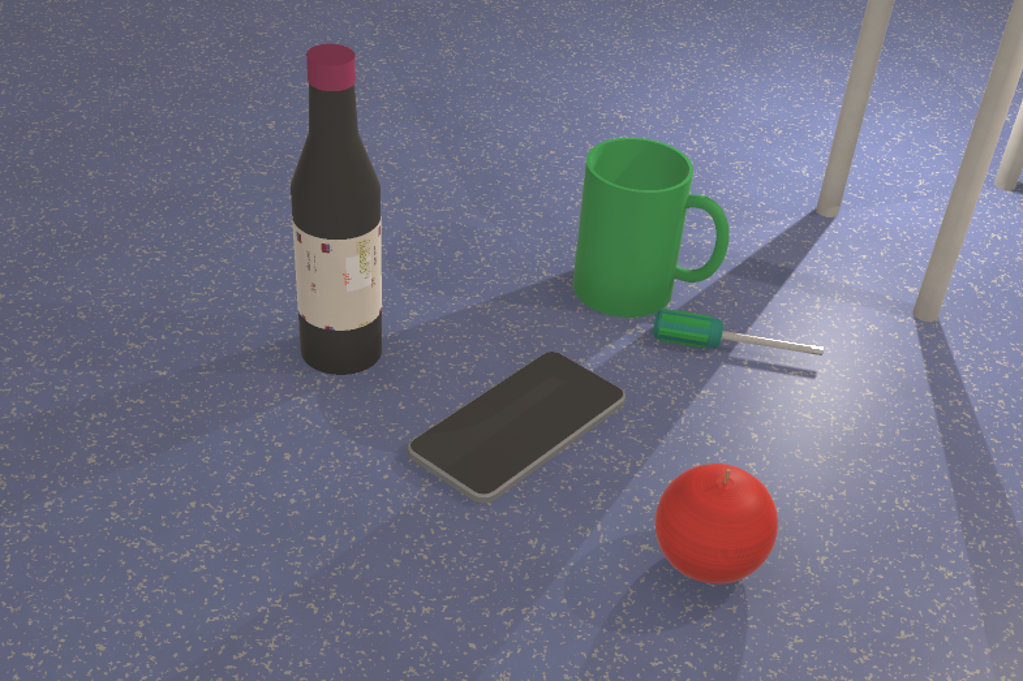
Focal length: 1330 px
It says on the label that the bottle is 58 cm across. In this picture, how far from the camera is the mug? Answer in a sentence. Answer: I'd say 991 mm.
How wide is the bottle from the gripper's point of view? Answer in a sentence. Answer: 58 cm can't be right. It looks like about 58 mm.
